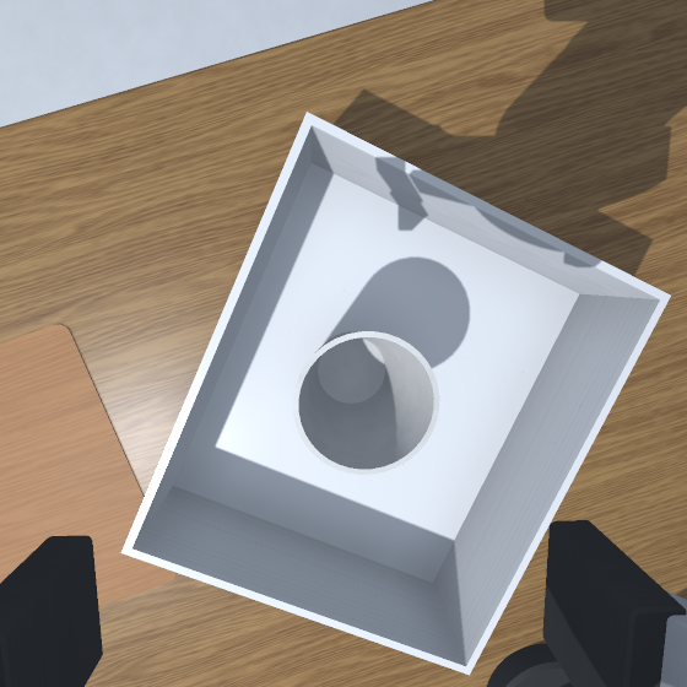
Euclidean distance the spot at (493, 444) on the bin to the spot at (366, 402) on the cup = 10.4 centimetres
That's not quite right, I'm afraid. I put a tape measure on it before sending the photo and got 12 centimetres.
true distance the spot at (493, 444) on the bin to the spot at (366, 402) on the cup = 12 centimetres
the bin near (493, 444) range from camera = 39.5 centimetres
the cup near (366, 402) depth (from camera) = 37 centimetres
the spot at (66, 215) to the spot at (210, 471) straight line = 22.7 centimetres
